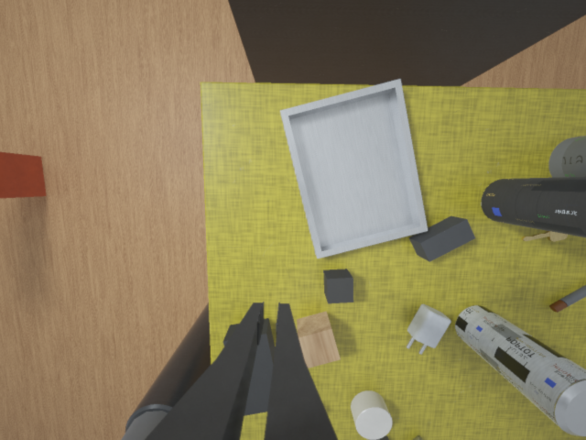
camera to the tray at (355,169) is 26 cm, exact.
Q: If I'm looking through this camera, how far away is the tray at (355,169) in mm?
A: 260 millimeters
